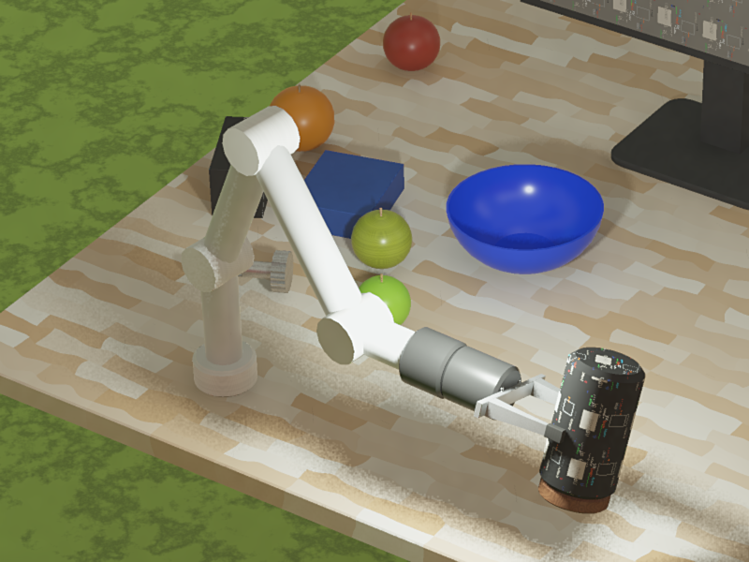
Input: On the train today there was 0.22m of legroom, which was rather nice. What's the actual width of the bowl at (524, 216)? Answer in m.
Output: My estimate is 0.17m.
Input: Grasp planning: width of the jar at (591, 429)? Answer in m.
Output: It measures about 0.07m.
